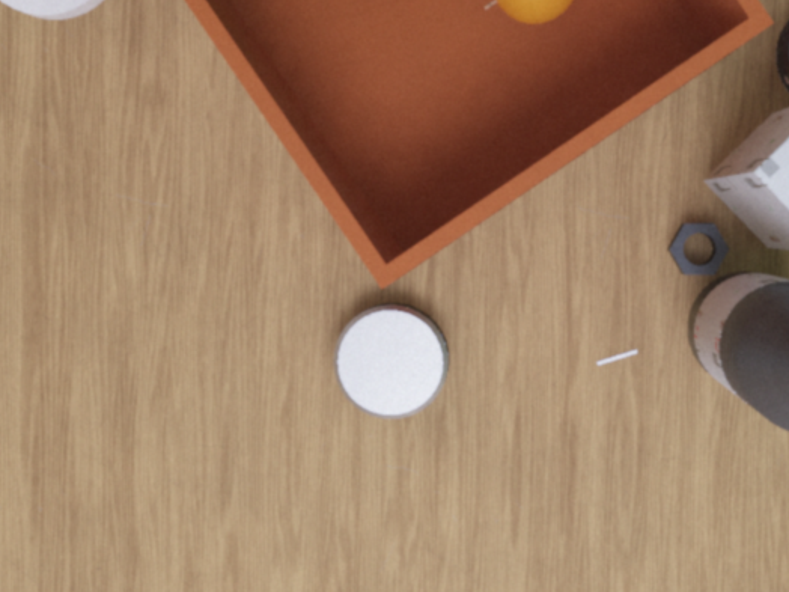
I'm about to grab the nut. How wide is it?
Roughly 1.8 inches
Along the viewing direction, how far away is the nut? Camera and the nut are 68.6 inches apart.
68.6 inches
